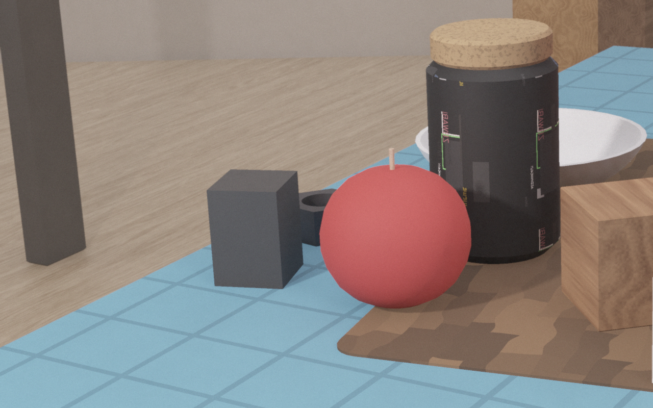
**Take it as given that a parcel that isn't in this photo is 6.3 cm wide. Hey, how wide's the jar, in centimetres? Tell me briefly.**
The jar: about 6.8 cm.

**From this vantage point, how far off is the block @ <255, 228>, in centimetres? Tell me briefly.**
Somewhere near 78.3 cm.

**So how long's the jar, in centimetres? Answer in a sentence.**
I'd put the jar at 13 cm.

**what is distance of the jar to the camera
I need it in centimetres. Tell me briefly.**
77.5 cm.

